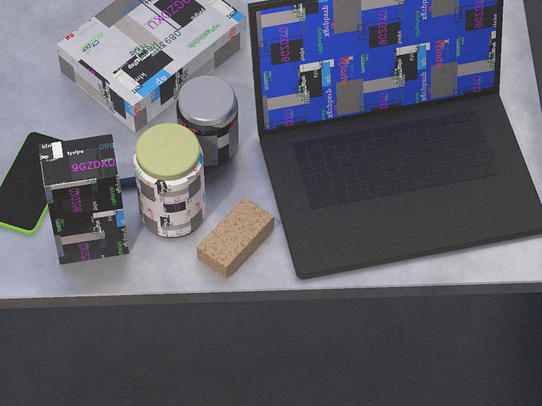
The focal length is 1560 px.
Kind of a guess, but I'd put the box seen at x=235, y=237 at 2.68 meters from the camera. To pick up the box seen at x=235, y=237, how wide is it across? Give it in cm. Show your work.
Distance: about 205.7 cm
Endpoints: (220, 222), (250, 251)
Size in the image = sqrt((250 - 220)^2 + (251 - 222)^2) = 42 px
True size = distance * size in the image / focal length = 205.7 * 42 / 1560 = 5.5 cm
